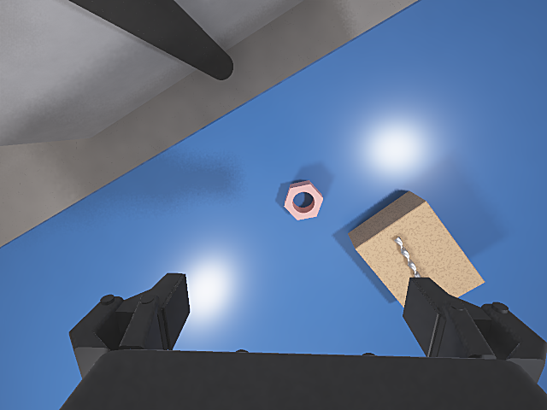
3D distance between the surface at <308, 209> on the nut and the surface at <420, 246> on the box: 12 centimeters
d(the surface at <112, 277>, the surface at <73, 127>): 74 centimeters
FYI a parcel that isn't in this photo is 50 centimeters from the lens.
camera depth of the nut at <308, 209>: 31 centimeters
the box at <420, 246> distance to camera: 29 centimeters
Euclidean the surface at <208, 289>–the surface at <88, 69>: 58 centimeters
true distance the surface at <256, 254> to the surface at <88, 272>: 24 centimeters
